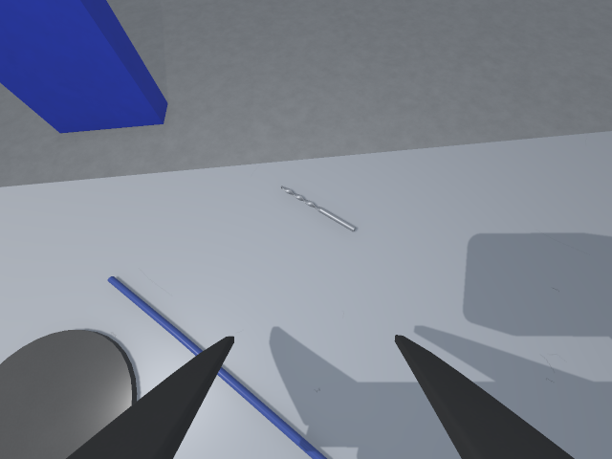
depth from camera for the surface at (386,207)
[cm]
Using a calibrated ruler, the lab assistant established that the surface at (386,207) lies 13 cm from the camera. It's 13 cm away.
